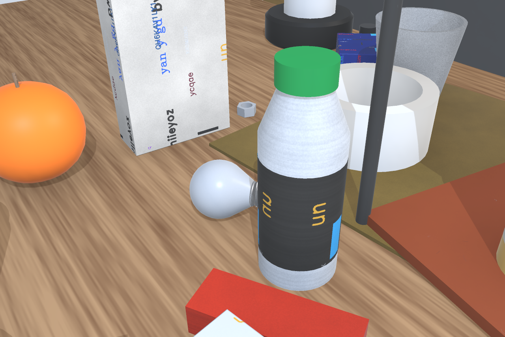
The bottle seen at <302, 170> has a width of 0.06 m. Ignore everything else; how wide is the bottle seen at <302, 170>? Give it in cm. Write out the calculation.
True size = 6.0 cm (from the question)
Answer: 6.0 cm
